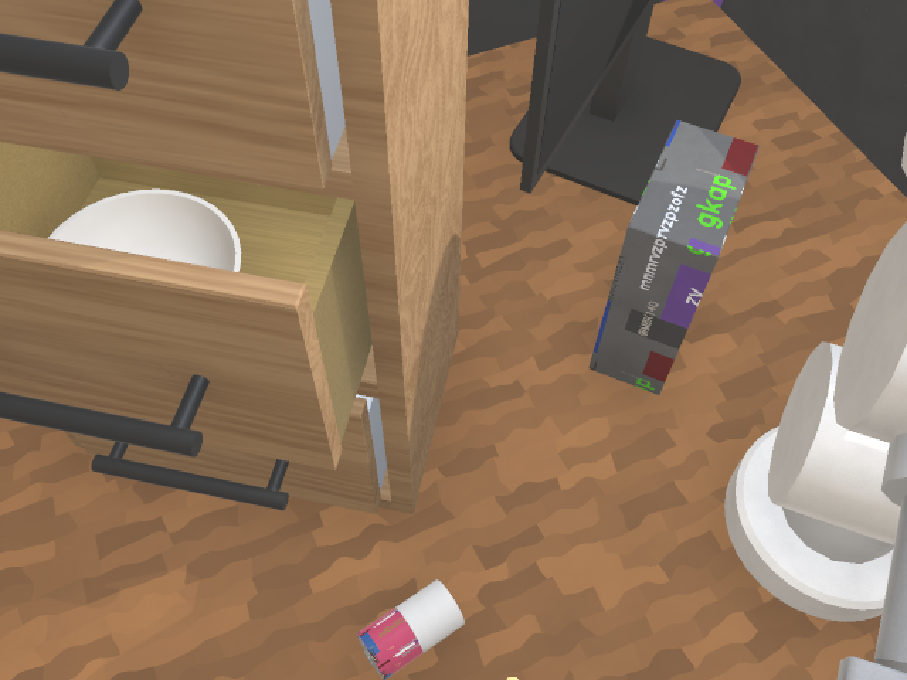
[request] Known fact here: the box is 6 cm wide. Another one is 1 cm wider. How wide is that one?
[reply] 7 cm
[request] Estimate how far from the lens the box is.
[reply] 56 cm
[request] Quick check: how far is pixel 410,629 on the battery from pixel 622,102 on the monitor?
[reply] 56 cm
